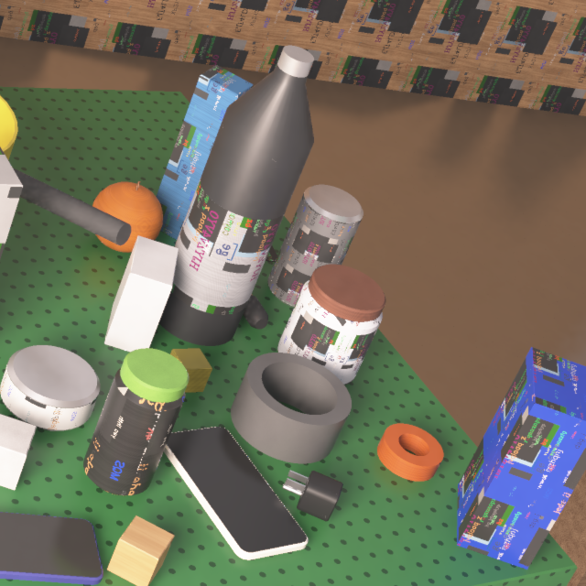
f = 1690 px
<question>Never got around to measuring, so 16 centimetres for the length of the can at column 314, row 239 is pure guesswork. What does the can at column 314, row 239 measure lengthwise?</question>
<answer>13 centimetres</answer>
